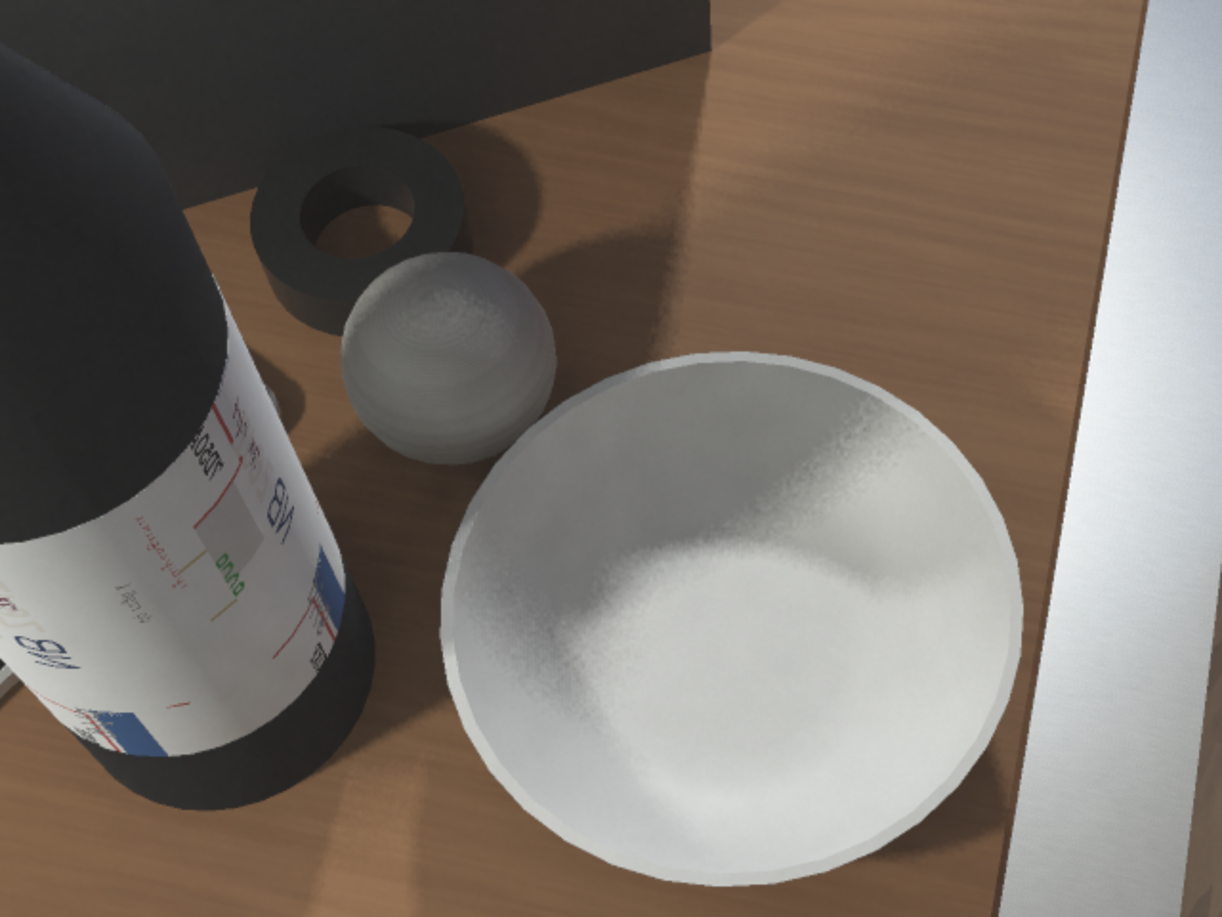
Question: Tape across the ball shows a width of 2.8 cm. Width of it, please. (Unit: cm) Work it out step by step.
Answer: Actual size ≈ 2.8 cm (from the question)
There's nothing to calculate: the width is 2.8 cm.
